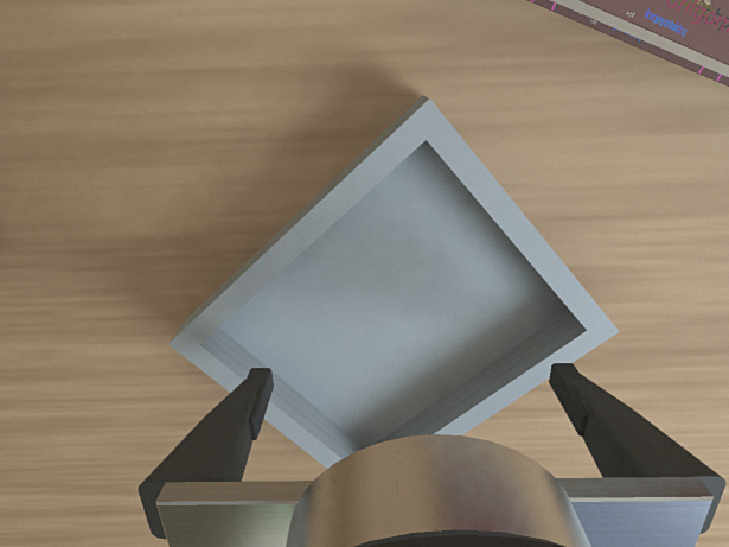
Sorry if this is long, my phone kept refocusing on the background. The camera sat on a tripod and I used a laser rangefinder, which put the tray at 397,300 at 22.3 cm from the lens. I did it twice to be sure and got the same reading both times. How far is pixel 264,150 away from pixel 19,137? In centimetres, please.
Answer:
Around 10.4 cm
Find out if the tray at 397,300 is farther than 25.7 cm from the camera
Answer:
No
